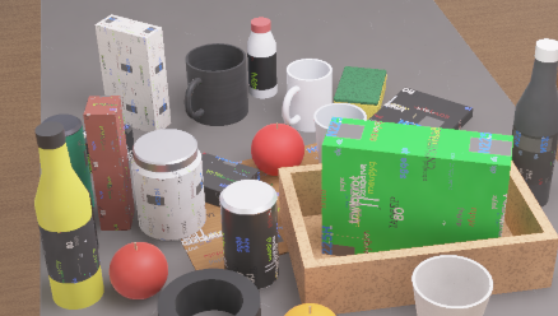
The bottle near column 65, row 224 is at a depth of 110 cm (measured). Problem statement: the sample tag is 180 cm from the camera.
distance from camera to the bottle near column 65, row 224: 110 cm
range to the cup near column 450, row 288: 112.3 cm
